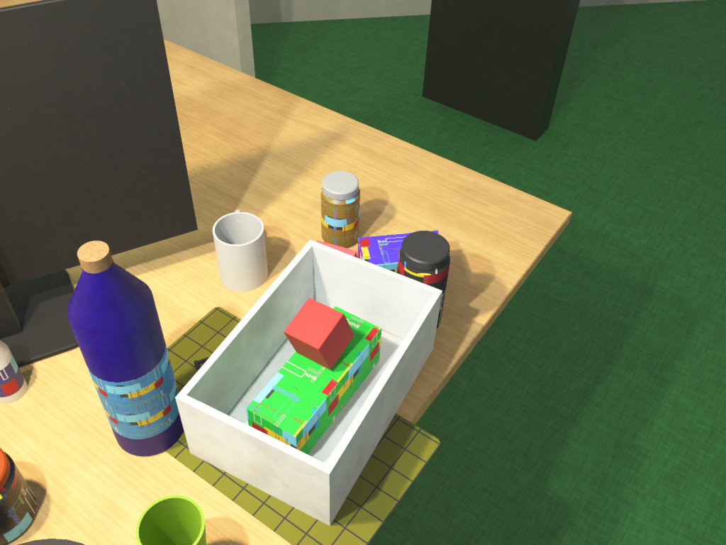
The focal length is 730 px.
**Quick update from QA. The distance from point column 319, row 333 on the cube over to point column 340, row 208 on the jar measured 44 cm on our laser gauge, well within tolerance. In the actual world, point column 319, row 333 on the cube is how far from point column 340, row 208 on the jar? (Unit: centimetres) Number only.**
44

